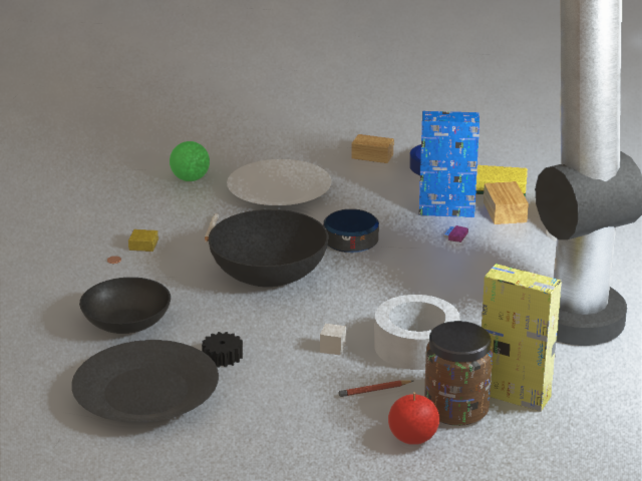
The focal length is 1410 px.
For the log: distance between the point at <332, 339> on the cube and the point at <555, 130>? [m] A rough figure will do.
0.8 meters

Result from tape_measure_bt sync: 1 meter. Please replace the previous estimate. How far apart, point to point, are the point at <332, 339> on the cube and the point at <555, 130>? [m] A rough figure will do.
1 meter

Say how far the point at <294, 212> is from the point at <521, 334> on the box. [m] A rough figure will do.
0.6 meters

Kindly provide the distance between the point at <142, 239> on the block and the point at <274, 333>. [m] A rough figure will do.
0.4 meters

